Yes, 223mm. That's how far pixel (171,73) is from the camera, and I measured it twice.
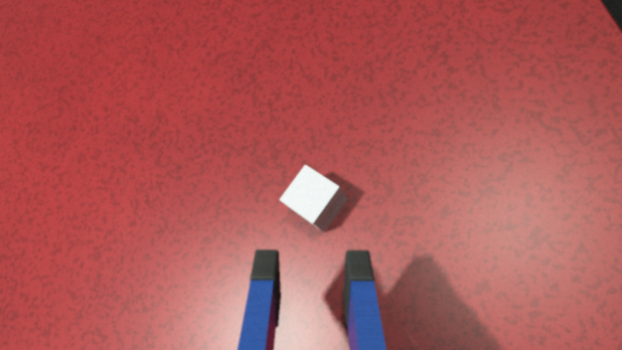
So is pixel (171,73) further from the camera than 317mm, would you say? no
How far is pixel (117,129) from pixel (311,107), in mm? 111
